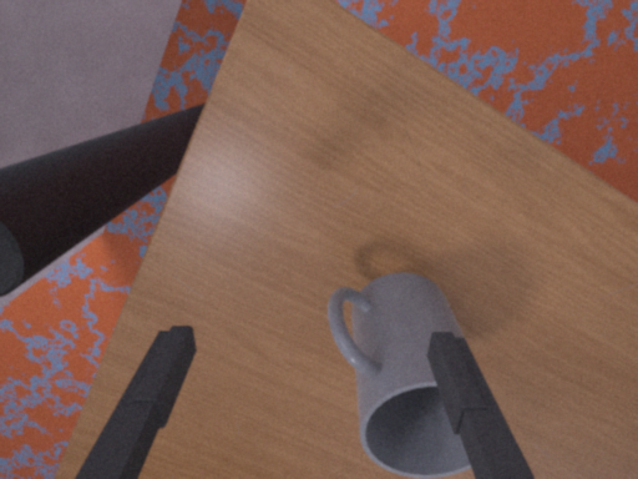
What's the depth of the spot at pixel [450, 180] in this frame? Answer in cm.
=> I'd estimate 26.1 centimetres.
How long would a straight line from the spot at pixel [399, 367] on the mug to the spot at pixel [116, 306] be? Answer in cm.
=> Around 132.5 centimetres.
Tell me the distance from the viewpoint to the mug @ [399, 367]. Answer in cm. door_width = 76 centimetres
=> It's 20.9 centimetres away.
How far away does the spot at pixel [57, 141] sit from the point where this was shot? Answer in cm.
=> Approximately 70.4 centimetres.
